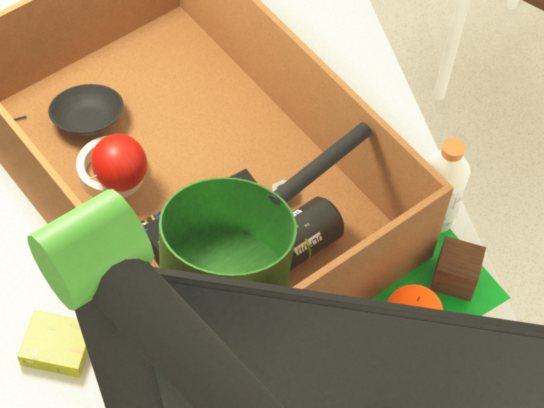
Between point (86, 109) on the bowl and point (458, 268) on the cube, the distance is 60.2cm.
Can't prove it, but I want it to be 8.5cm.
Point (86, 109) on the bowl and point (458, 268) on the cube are 60.2cm apart.
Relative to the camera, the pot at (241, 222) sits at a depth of 150.2cm.
